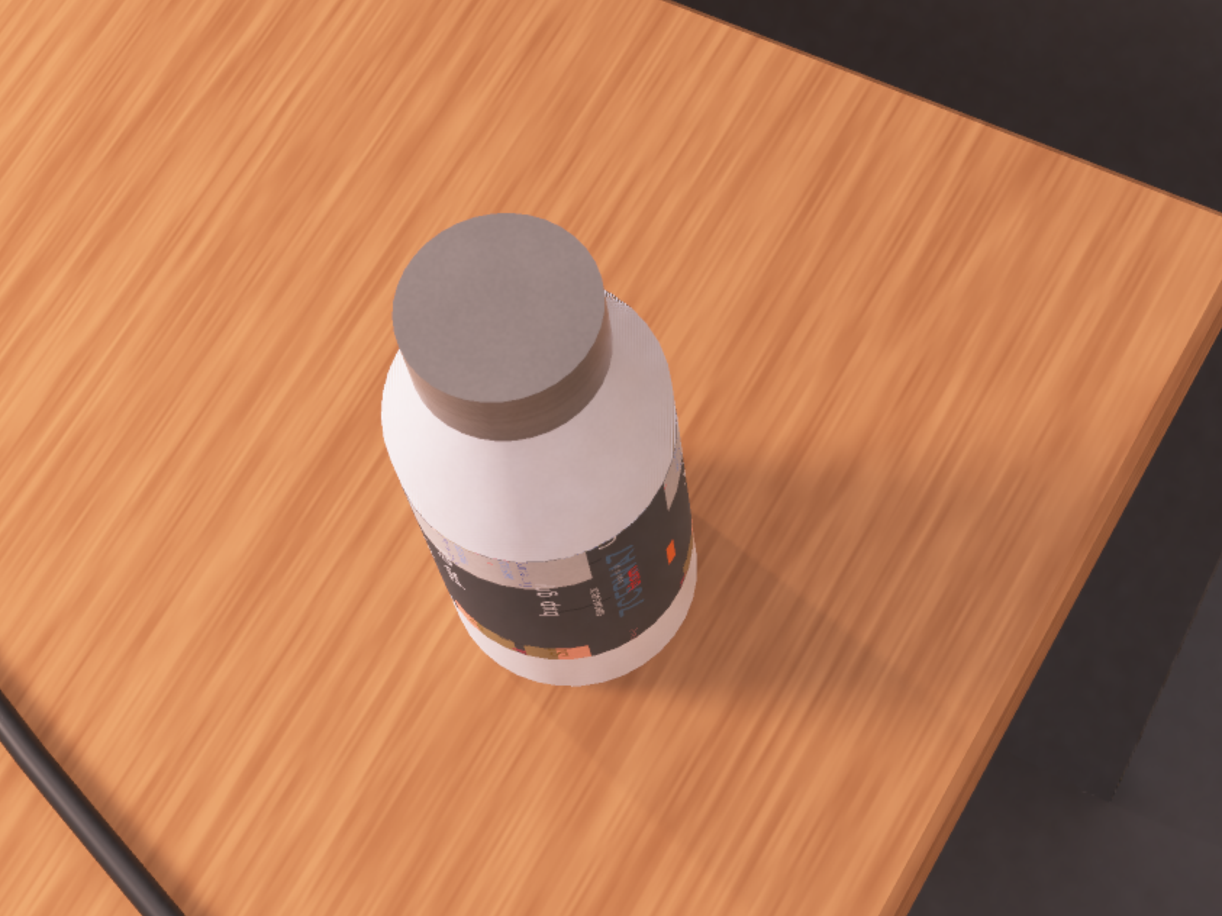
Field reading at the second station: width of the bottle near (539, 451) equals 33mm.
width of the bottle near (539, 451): 33mm
